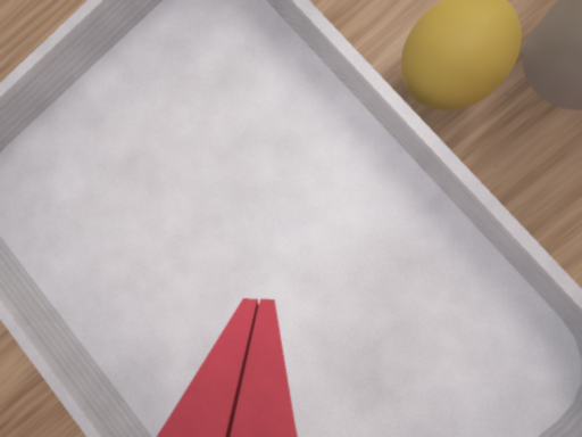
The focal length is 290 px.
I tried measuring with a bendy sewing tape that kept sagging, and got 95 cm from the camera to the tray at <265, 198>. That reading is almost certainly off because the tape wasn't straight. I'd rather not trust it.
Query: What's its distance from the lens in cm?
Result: 13.4 cm
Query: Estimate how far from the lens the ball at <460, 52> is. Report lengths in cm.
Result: 9.6 cm
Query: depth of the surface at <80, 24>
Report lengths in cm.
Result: 12.4 cm
